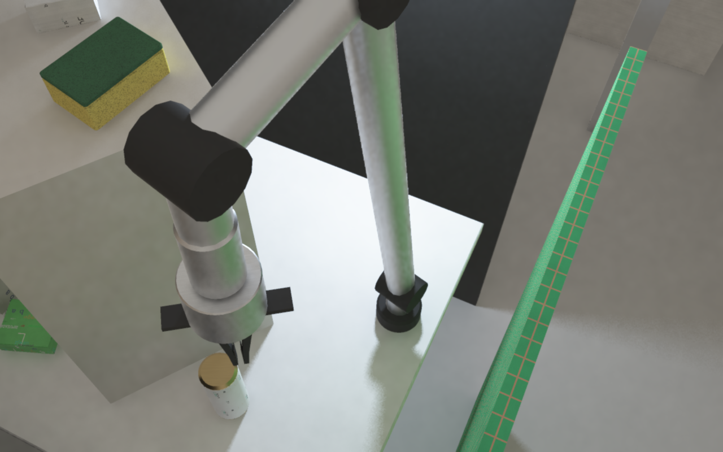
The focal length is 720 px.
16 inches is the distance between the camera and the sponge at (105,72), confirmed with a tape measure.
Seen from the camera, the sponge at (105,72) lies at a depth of 16 inches.
